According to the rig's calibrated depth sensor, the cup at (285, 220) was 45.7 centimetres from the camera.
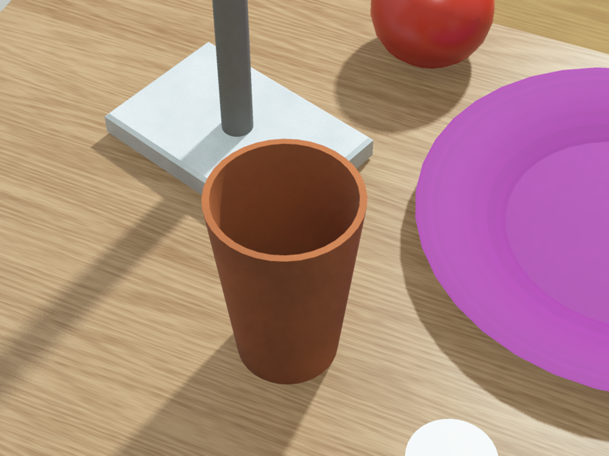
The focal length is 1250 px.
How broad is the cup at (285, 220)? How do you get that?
Distance from the camera = 45.7 cm, as given
Opposite edges: (219, 277), (359, 242)
Apparent size = √((359 - 219)² + (277 - 242)²) = 144 px
Real size = distance from the camera · apparent size / focal length = 45.7 · 144 / 1250 = 5.3 cm
